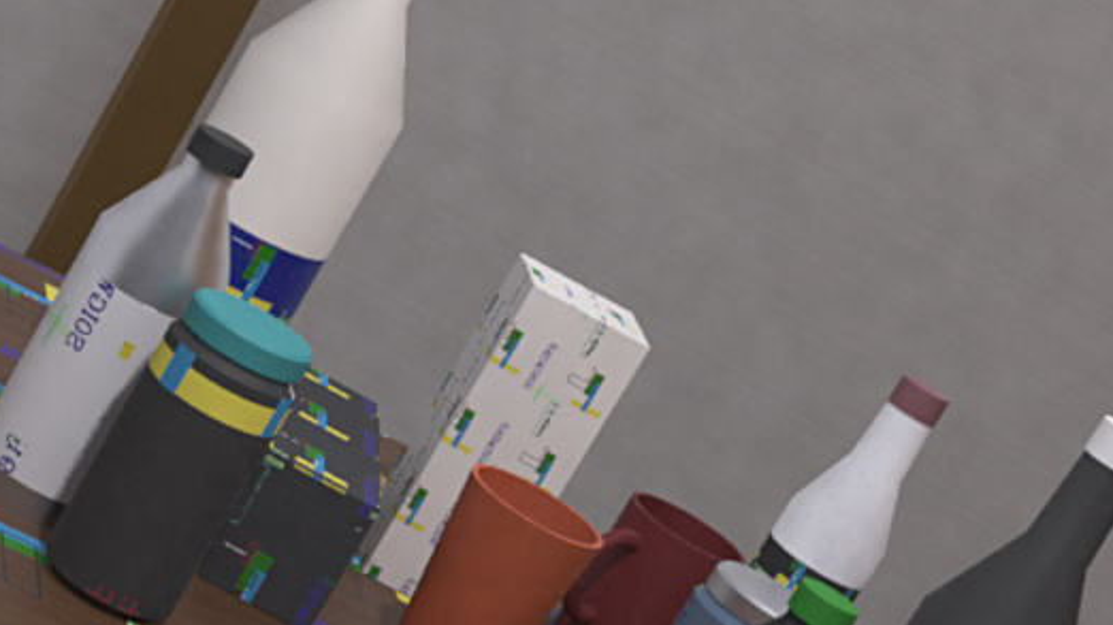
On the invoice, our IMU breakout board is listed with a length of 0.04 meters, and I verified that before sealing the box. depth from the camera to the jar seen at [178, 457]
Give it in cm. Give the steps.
Actual size ≈ 15.4 cm
Opposite edges: (94, 604), (262, 310)
Size in the image = √((262 − 94)² + (604 − 310)²) = 339 px
Focal length ≈ 2960 px
Depth = focal length × actual size ÷ size in the image = 2960 × 15.4 ÷ 339 = 134.5 cm
